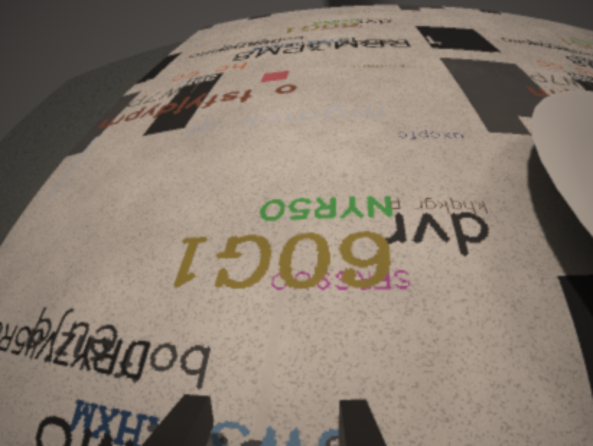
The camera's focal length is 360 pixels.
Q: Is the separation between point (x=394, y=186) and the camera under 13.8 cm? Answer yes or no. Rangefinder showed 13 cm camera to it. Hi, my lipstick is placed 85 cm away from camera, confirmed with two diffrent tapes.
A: yes
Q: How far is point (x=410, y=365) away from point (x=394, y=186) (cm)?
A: approx. 7 cm
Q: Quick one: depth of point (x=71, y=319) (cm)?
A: approx. 10.8 cm
